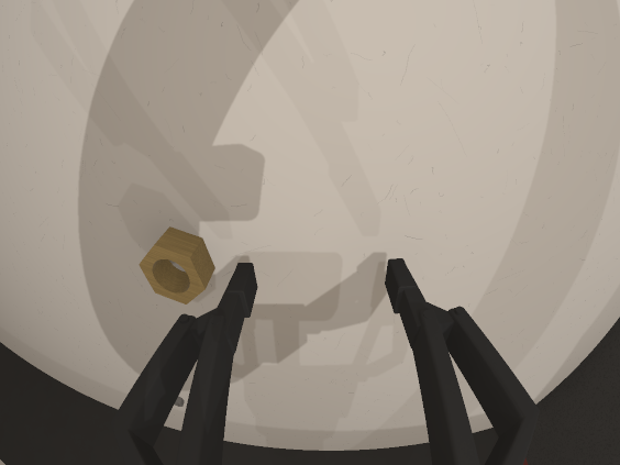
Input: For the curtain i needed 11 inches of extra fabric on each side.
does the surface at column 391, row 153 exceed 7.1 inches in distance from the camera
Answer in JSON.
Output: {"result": false}
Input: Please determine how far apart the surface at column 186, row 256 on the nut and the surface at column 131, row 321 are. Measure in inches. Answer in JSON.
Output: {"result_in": 5.2}
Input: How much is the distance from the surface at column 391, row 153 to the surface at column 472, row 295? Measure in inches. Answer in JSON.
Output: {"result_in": 5}
